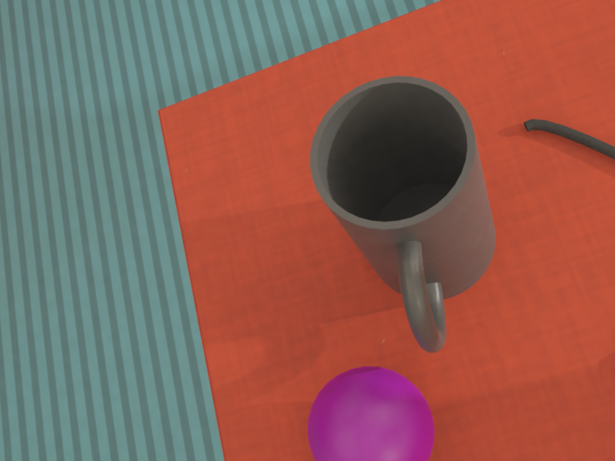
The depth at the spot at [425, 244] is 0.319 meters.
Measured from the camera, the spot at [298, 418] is 0.398 meters away.
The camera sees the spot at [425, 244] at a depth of 0.319 meters.
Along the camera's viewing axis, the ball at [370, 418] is 0.332 meters out.
